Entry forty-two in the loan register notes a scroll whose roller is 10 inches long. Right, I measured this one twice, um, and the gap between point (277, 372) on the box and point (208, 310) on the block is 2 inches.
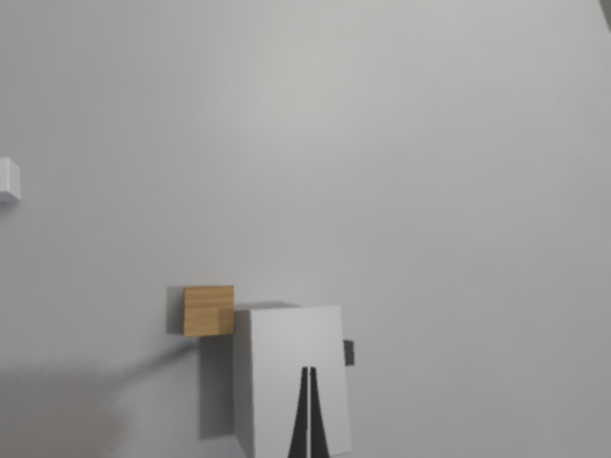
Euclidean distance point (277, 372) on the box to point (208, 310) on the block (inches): 2
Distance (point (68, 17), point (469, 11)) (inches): 13
